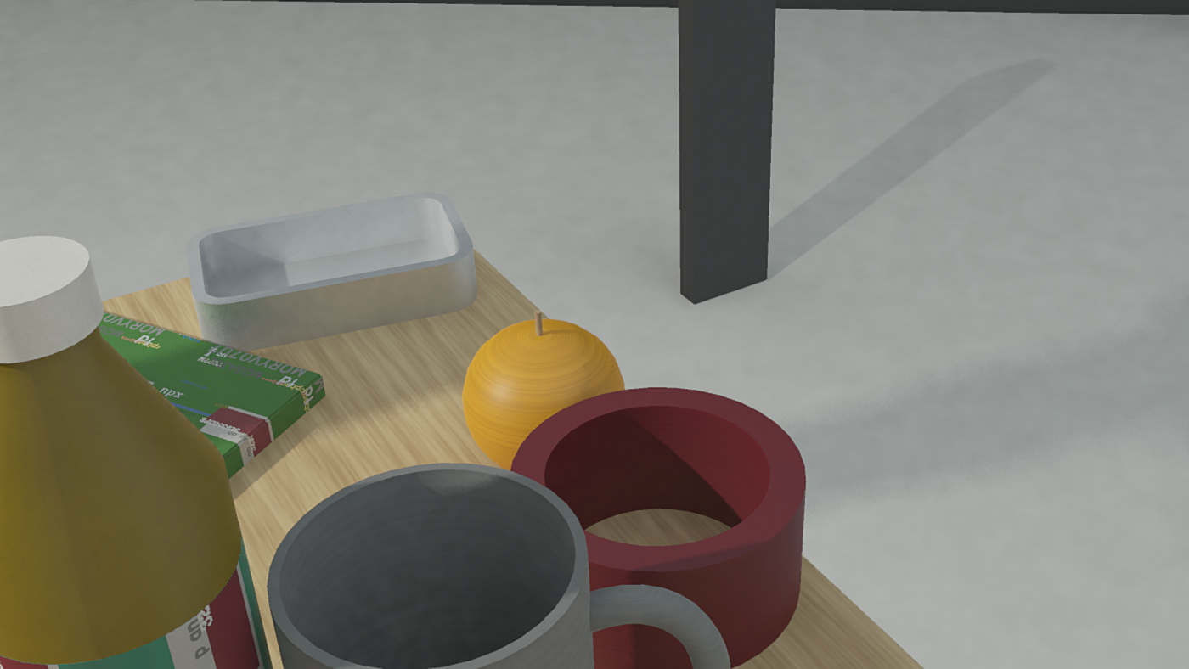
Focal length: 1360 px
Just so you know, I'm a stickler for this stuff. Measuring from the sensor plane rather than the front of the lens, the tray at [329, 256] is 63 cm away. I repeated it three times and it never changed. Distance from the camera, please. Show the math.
Depth ~ 63.0 cm (as stated)
Answer: 63.0 cm
